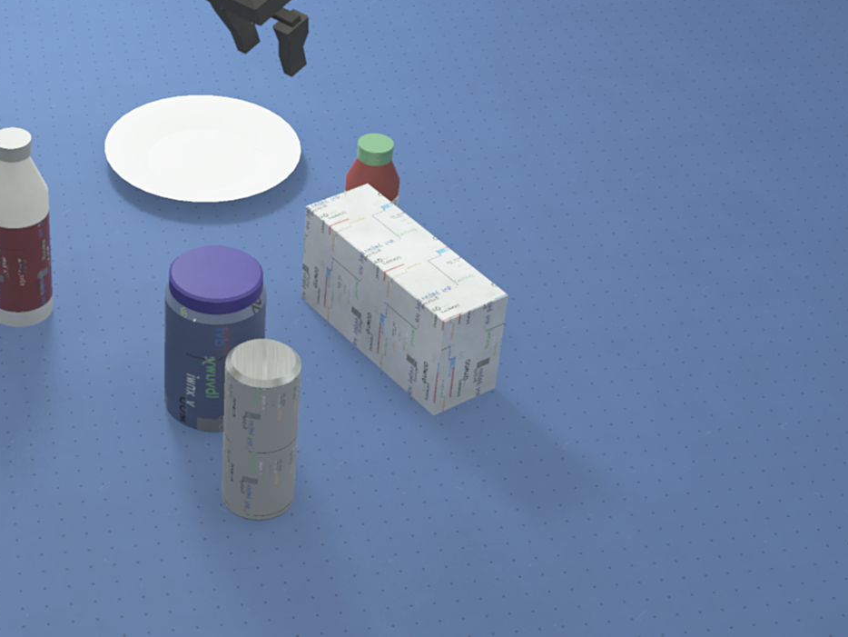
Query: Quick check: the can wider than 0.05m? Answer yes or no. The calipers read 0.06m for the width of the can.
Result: Yes.
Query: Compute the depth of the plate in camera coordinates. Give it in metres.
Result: 2.01m.
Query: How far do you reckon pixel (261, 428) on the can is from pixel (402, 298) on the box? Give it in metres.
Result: 0.23m.
